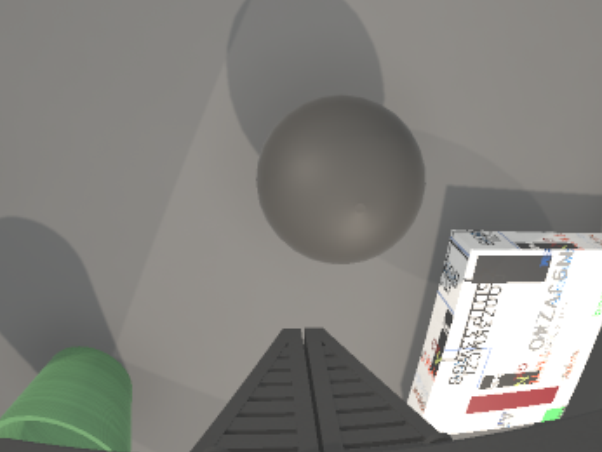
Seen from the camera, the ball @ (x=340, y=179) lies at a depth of 18.3 centimetres.
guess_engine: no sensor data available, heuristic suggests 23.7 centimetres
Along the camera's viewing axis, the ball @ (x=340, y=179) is 18.3 centimetres out.
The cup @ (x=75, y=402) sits 22.5 centimetres from the camera.
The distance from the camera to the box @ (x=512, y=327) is 27.6 centimetres.
